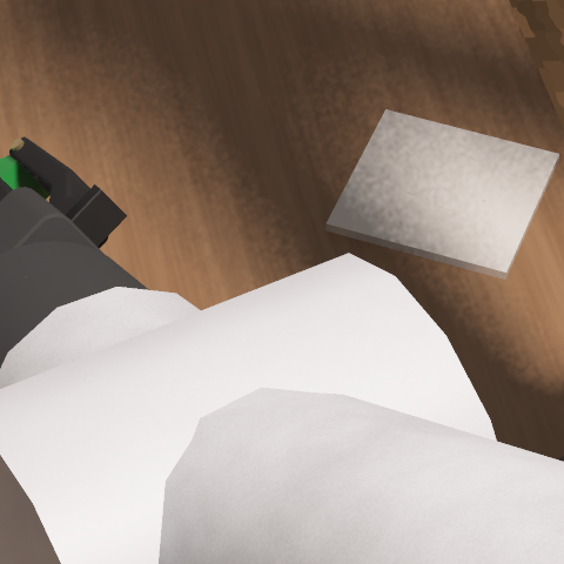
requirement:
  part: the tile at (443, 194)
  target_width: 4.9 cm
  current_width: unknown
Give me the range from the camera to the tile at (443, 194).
approximately 106.9 cm
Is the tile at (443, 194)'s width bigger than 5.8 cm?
yes
